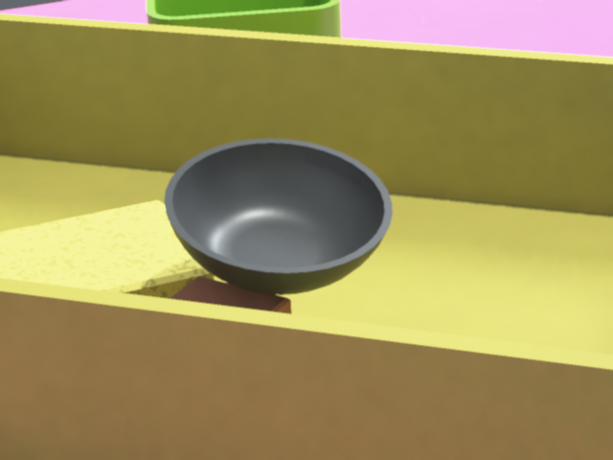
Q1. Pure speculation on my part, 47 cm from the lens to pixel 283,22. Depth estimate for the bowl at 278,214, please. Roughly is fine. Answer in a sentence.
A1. The camera sees the bowl at 278,214 at a depth of 63 cm.

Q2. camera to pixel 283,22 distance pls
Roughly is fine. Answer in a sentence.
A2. The distance from the camera to pixel 283,22 is 82 cm.

